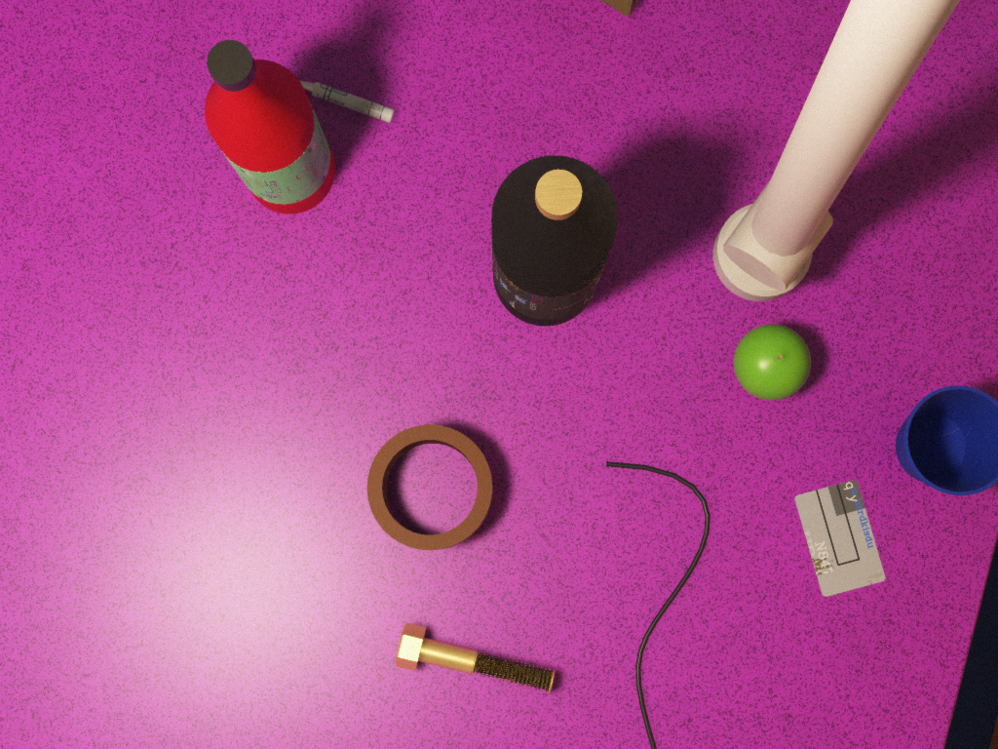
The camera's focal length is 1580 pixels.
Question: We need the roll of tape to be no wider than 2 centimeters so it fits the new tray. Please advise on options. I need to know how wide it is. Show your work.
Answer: Distance ≈ 125.9 cm
Opposite edges: (367, 487), (492, 487)
Span in pixels = 492 - 367 = 125 px
True span = distance · span in pixels / focal length = 125.9 · 125 / 1580 = 10.0 cm
